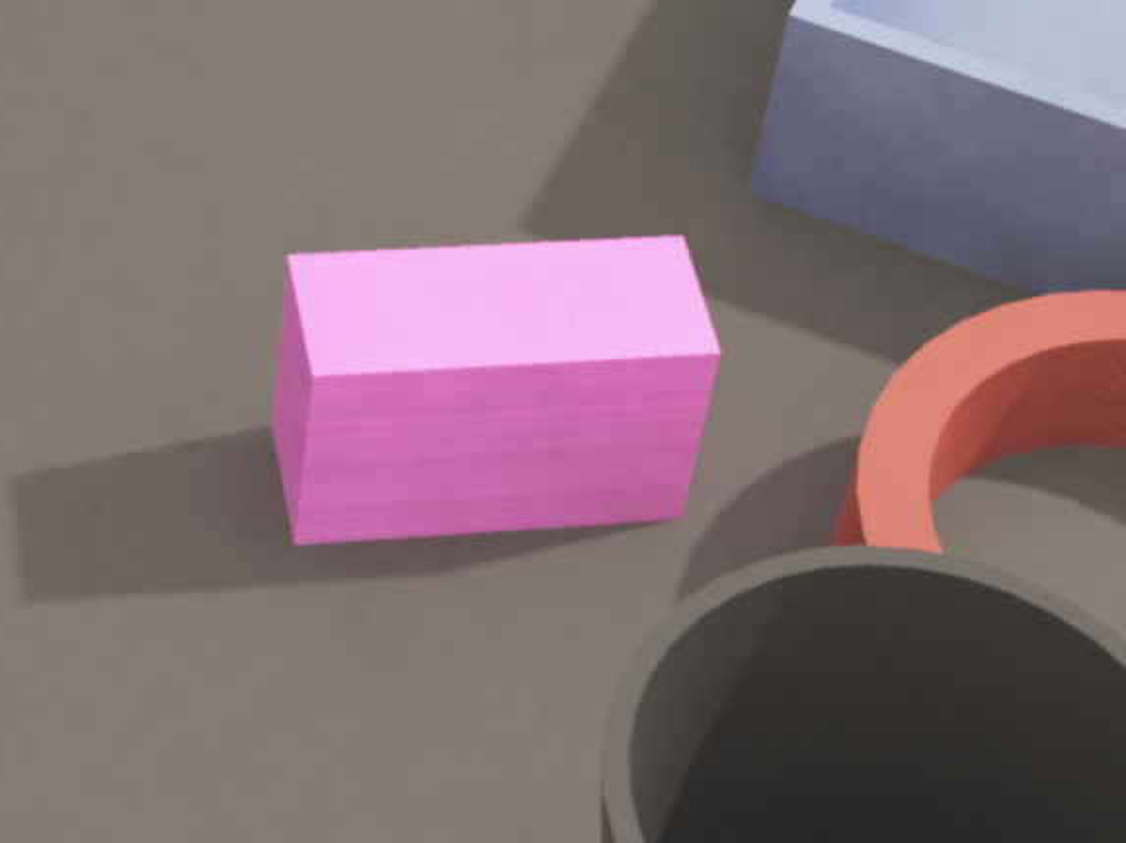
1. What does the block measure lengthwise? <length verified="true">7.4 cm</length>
7.4 cm
